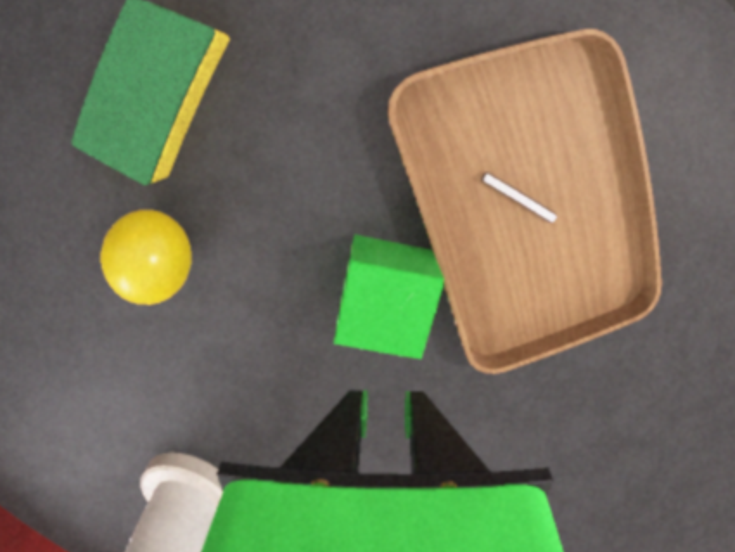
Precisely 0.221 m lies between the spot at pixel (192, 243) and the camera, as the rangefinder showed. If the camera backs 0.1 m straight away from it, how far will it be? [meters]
0.321 m.
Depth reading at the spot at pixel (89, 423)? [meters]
0.272 m.
